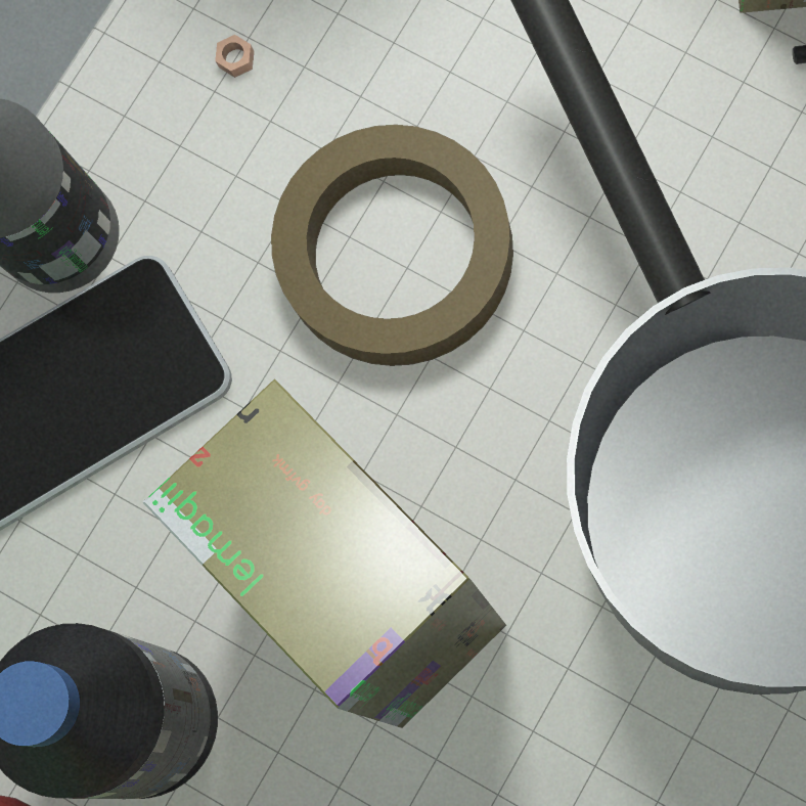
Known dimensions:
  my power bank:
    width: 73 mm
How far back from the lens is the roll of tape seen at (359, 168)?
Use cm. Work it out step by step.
Physical size ≈ 10.7 cm
Edges: (276, 274), (508, 216)
Apparent size = √((508 − 276)² + (274 − 216)²) = 239 px
Focal length ≈ 1830 px
Distance = focal length × physical size ÷ apparent size = 1830 × 10.7 ÷ 239 = 81.9 cm
